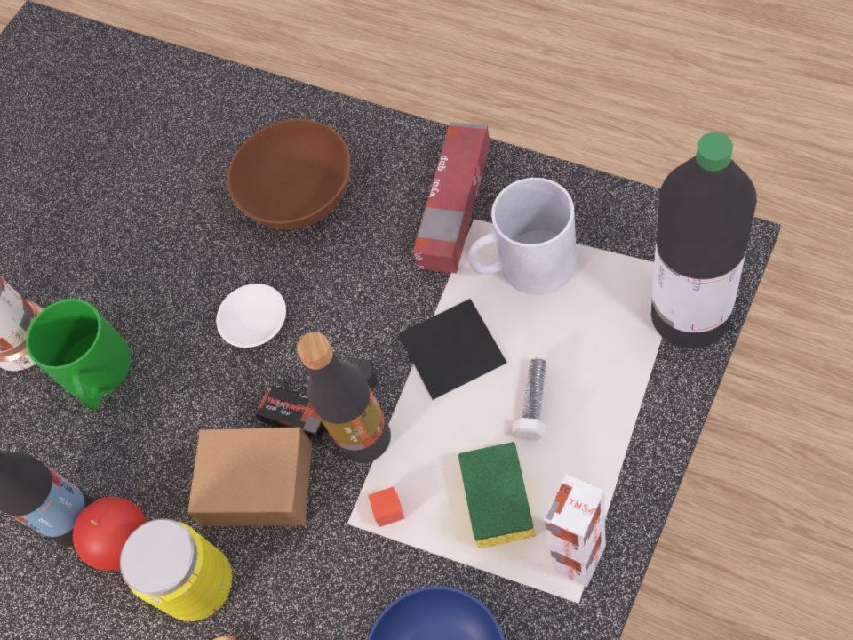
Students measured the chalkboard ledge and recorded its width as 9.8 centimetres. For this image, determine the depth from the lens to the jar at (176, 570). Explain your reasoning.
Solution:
Actual span ≈ 7.8 cm
Edges: (152, 605), (199, 534)
Span in the image = √((199 − 152)² + (605 − 534)²) = 85 px
Focal length ≈ 1040 px
Distance = focal length × actual span ÷ span in the image = 1040 × 7.8 ÷ 85 = 95.4 cm
